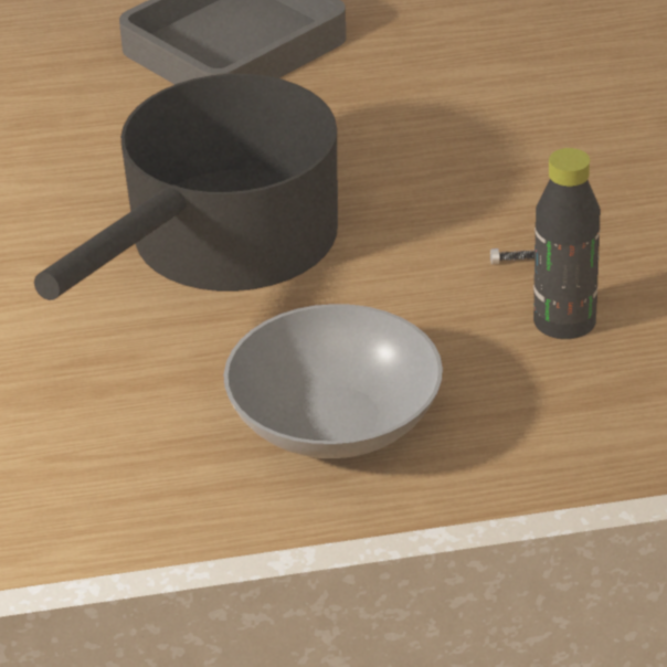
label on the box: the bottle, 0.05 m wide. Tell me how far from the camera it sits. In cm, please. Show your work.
Real size = 5.0 cm (your figure)
Edge pixels: (534, 242), (598, 245)
Size in pixels = sqrt((598 - 534)^2 + (245 - 242)^2) = 64 px
Focal length: about 2390 px
Depth = focal length * real size / size in pixels = 2390 * 5.0 / 64 = 186.7 cm
